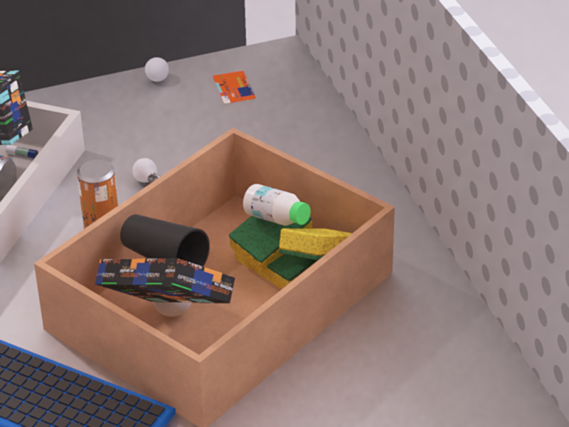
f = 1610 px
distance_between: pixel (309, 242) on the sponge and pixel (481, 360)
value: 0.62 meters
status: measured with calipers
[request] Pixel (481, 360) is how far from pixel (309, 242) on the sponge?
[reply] 0.62 meters
